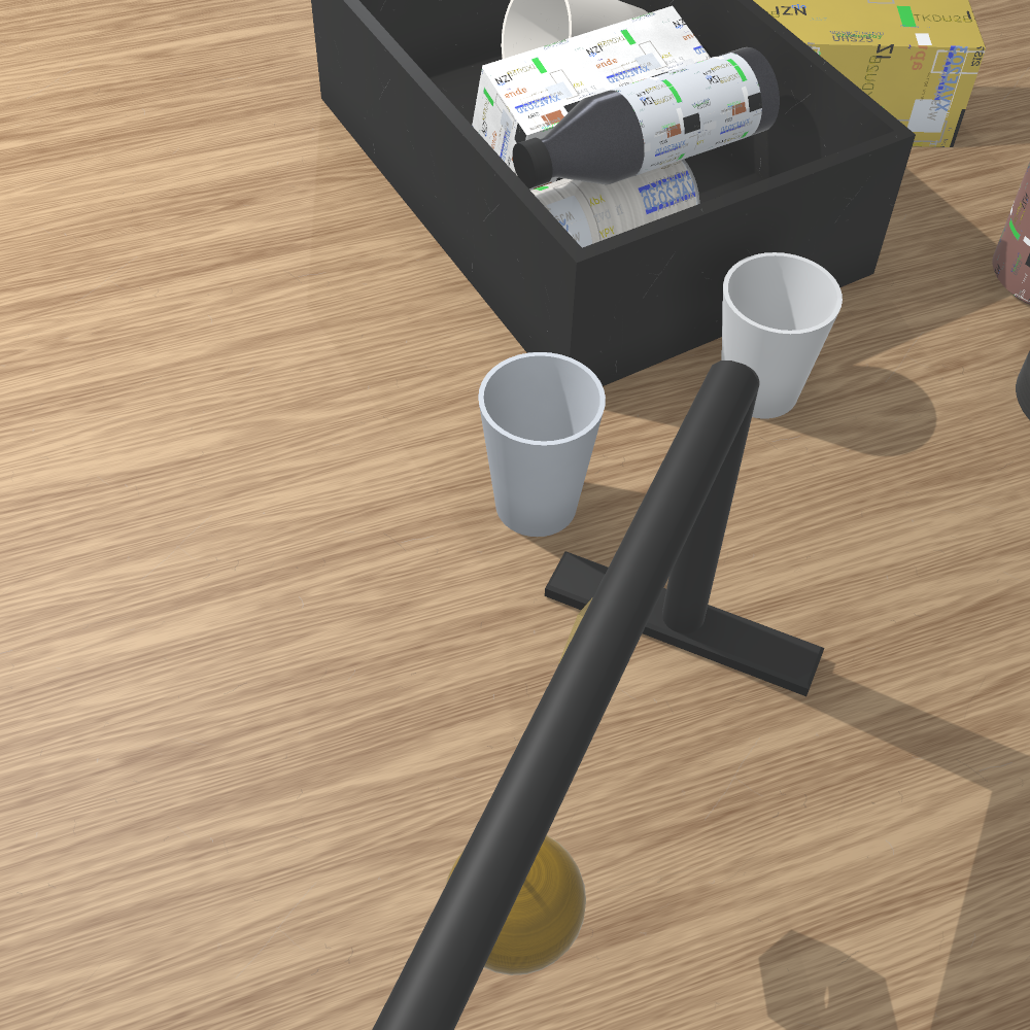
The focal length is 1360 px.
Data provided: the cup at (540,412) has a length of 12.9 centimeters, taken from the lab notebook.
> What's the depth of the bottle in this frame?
approx. 105.2 centimeters
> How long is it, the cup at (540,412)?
12.9 centimeters
